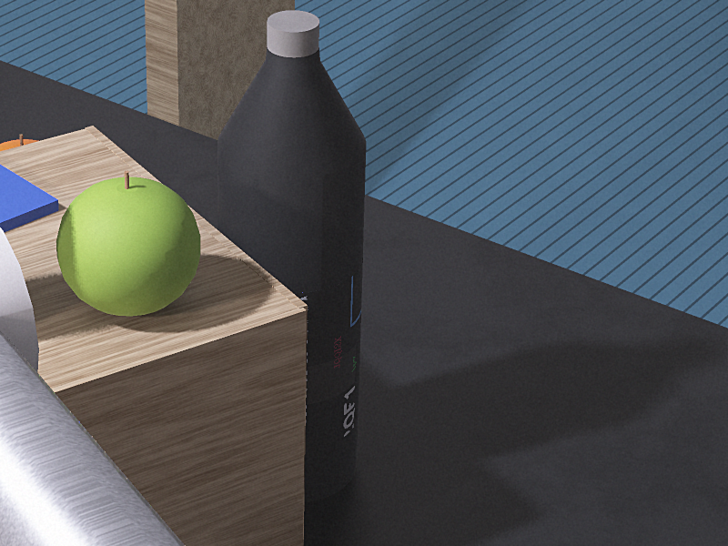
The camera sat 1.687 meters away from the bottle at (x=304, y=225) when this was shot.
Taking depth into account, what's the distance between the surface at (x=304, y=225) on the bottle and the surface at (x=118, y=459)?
0.23 meters.
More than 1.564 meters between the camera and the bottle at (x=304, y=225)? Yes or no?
Yes.
